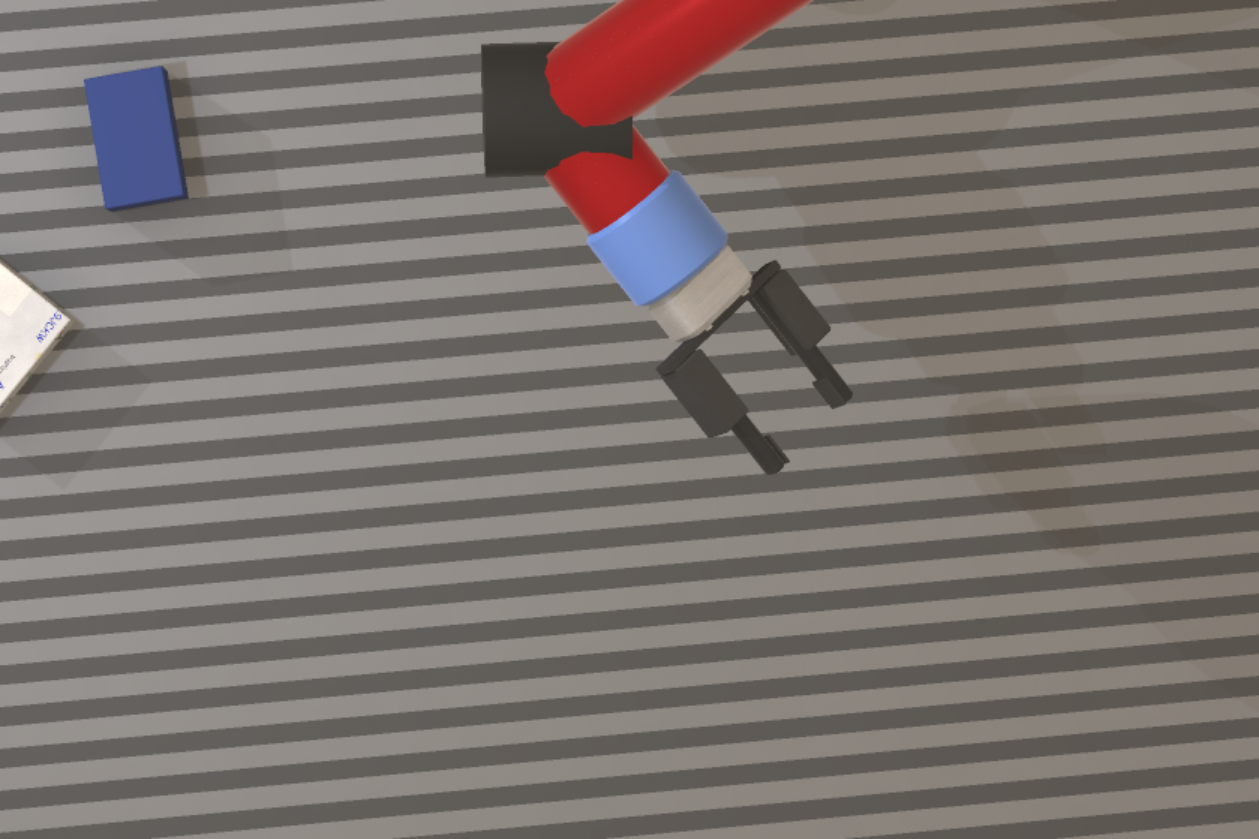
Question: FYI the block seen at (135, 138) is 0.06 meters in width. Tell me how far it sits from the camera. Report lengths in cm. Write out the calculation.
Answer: Physical span = 6.0 cm (given)
Edges: (94, 145), (177, 131)
Span in pixels = √((177 − 94)² + (145 − 131)²) = 84 px
Focal length ≈ 2750 px
Distance from the camera = focal length × physical span / span in pixels = 2750 × 6.0 / 84 = 196.4 cm
